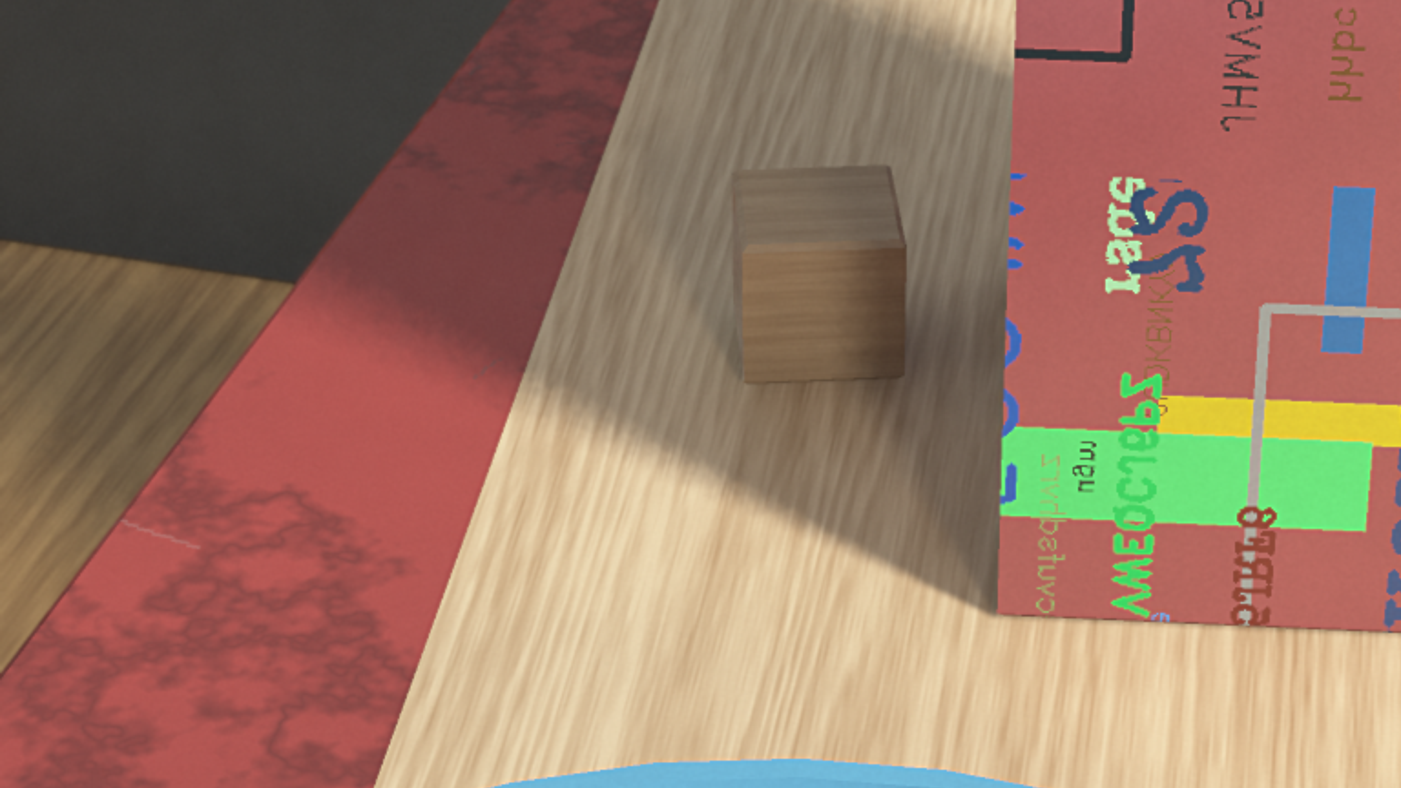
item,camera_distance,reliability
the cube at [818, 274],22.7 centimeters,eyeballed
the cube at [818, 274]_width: 2.2 centimeters
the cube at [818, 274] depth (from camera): 52.6 centimeters
